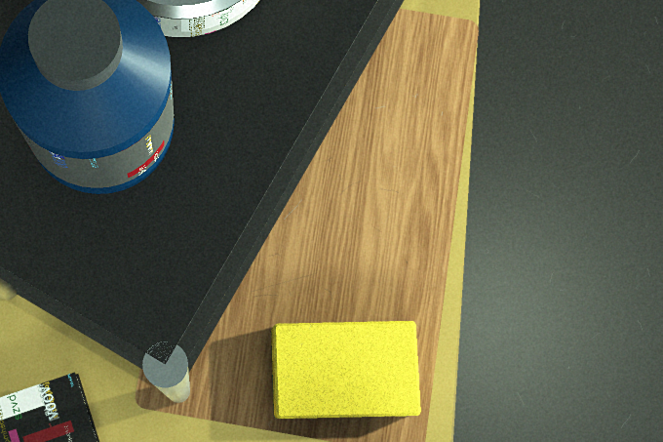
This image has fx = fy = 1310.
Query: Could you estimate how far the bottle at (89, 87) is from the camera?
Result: 17 in
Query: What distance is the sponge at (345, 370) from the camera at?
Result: 39.5 in
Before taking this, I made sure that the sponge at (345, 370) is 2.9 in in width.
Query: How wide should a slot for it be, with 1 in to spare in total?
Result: 3.9 in
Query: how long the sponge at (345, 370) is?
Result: 4.5 in
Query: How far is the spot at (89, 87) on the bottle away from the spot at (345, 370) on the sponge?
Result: 25.4 in
